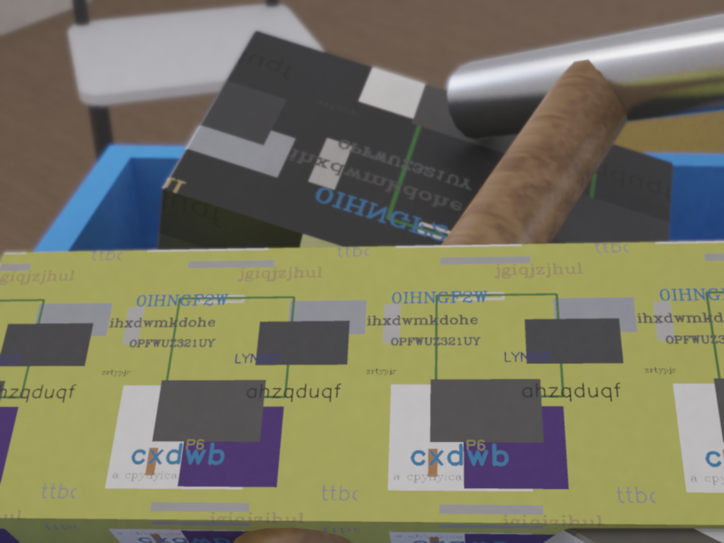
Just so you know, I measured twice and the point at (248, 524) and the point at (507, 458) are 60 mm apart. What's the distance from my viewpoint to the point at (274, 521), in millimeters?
238 mm
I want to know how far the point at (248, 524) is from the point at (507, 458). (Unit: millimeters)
60 mm
